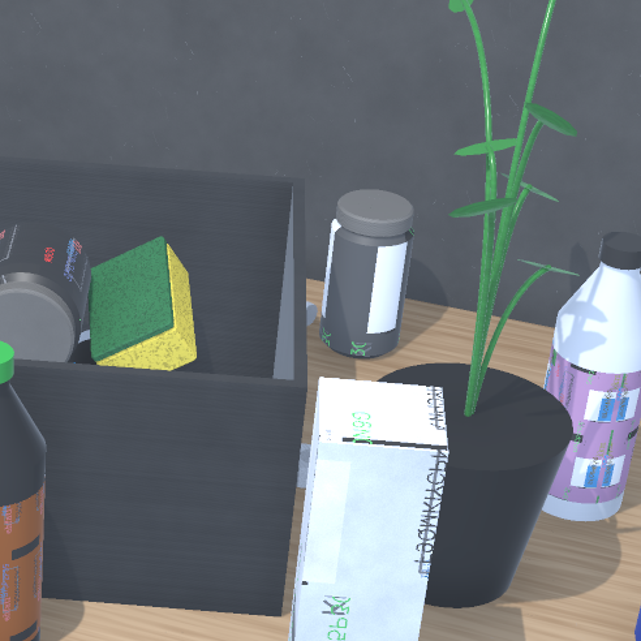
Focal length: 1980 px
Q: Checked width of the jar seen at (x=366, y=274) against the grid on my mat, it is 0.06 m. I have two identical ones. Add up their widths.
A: 0.12 m
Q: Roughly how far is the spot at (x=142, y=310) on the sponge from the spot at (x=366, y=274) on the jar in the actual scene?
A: 0.22 m
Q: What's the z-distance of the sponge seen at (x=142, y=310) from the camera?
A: 1.32 m
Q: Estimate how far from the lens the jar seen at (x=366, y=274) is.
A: 1.47 m
